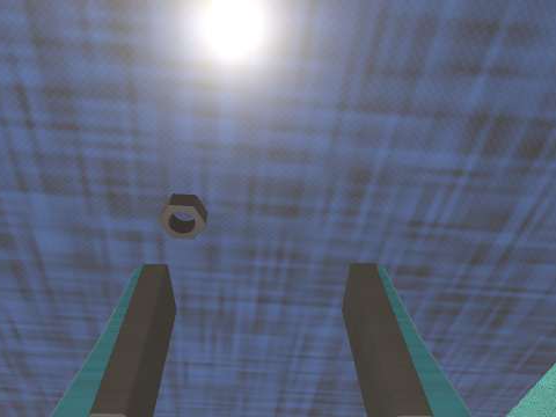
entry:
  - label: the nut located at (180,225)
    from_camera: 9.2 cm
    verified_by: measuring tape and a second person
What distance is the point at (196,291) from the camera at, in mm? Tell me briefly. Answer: Seen from the camera, the point at (196,291) lies at a depth of 109 mm.
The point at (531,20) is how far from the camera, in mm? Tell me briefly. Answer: Measured from the camera, the point at (531,20) is 73 mm away.
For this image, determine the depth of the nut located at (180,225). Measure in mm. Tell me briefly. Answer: The distance from the camera to the nut located at (180,225) is 92 mm.
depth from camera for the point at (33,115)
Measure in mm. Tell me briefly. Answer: The point at (33,115) is at a depth of 76 mm.
